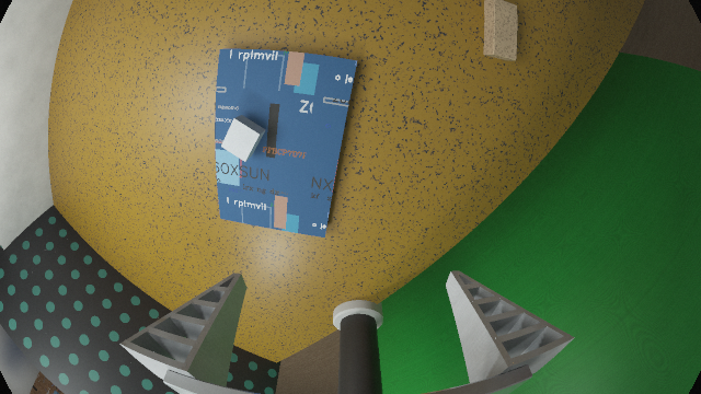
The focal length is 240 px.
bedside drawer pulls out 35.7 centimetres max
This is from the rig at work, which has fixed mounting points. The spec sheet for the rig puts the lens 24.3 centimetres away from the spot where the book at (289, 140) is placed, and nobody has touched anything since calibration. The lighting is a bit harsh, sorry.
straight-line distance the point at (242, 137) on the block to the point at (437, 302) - 69.7 centimetres
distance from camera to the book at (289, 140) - 24.3 centimetres
